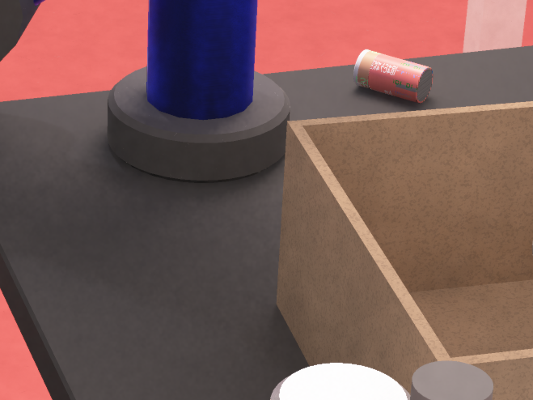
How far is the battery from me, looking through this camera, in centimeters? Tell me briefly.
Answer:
Roughly 154 cm from the viewpoint.
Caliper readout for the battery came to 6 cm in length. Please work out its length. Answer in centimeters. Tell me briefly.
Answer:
6 cm, going by the figure you gave.
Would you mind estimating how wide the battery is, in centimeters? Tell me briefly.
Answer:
3 cm wide.
